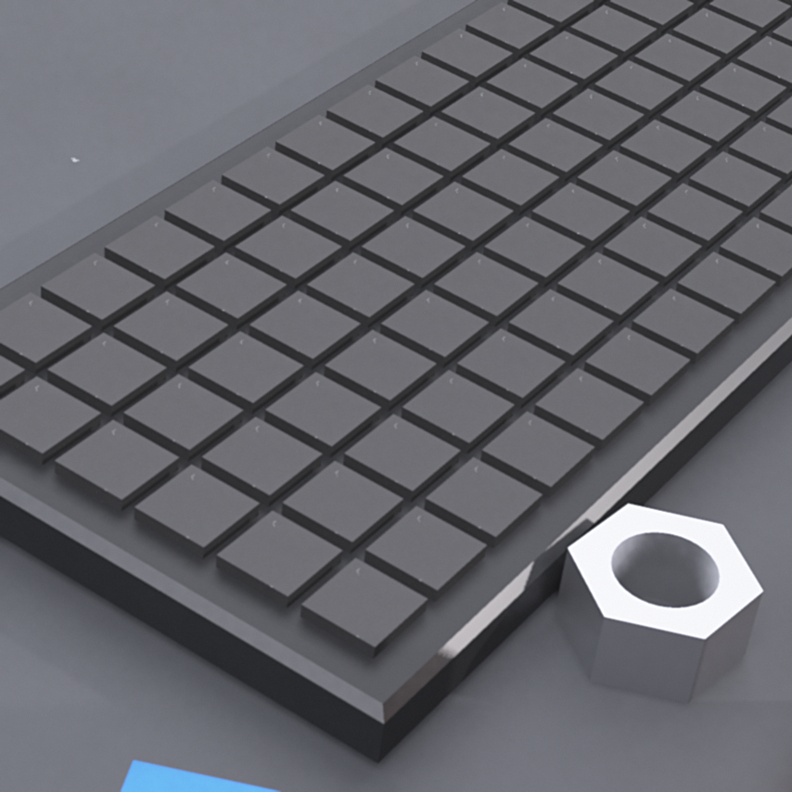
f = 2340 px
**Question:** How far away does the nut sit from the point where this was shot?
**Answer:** roughly 0.448 meters

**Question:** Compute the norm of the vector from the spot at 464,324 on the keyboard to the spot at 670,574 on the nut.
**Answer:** roughly 0.073 meters

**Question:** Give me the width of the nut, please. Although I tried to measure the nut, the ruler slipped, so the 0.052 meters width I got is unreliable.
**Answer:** roughly 0.037 meters

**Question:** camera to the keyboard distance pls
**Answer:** roughly 0.483 meters

